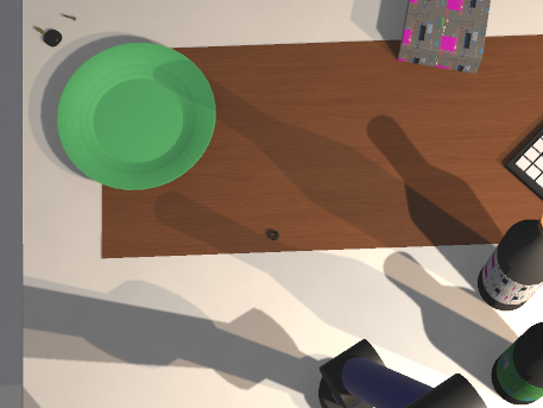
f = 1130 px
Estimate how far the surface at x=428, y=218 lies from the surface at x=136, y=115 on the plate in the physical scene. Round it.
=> approx. 45 centimeters
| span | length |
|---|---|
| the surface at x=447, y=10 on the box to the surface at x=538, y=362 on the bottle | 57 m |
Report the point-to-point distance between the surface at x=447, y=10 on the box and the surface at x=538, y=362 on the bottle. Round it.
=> 57 m can't be right. It looks like about 57 centimeters.
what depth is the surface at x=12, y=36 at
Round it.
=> approx. 246 centimeters
